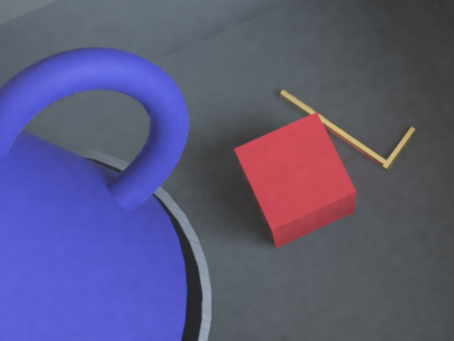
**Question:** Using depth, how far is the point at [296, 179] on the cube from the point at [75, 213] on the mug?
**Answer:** 10.3 cm

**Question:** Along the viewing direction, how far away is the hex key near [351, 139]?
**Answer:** 37.5 cm

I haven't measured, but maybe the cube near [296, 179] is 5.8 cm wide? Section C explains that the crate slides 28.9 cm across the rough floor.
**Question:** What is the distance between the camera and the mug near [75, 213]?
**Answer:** 25.6 cm

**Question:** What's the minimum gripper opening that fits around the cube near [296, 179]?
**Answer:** 3.1 cm

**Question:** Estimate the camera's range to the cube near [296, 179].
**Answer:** 34.3 cm

